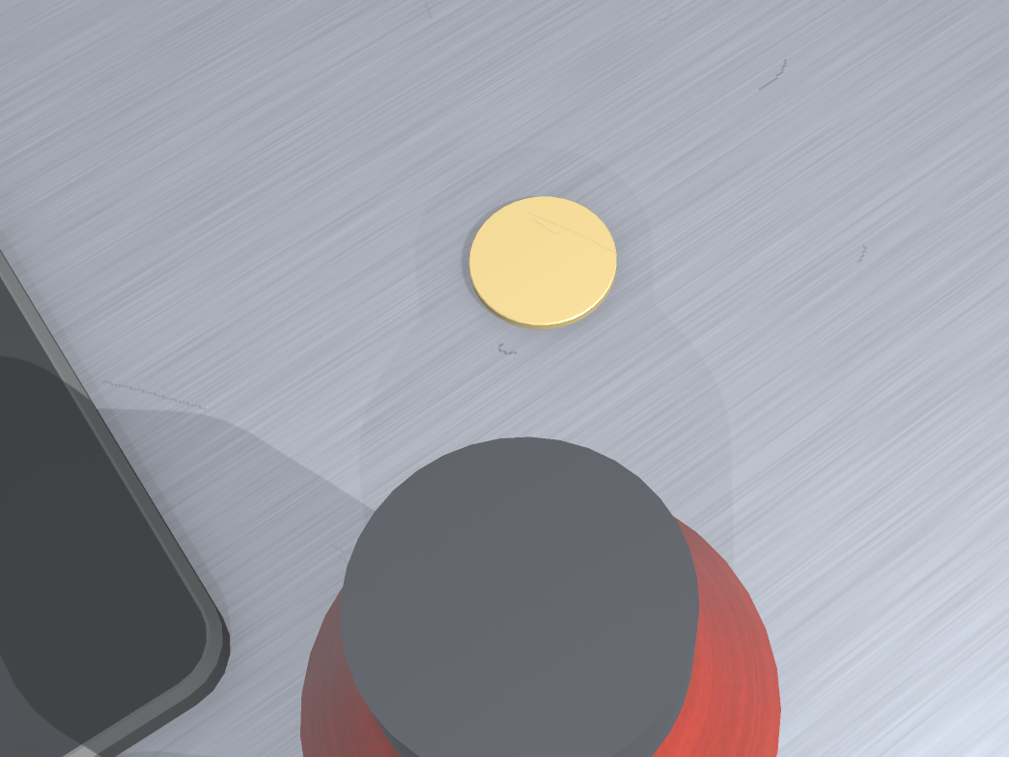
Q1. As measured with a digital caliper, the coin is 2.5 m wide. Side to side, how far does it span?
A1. It looks closer to 2.5 cm, so I'd double-check that 2.5 m.

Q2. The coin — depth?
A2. Around 27 cm

